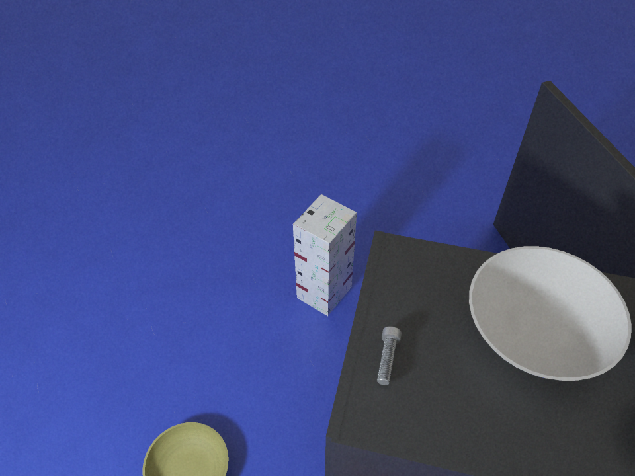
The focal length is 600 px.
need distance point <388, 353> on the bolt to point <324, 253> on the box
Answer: About 0.31 m.
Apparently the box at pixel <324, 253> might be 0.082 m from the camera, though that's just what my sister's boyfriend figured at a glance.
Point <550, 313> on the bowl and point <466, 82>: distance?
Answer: About 0.891 m.
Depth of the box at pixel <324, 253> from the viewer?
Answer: About 0.875 m.
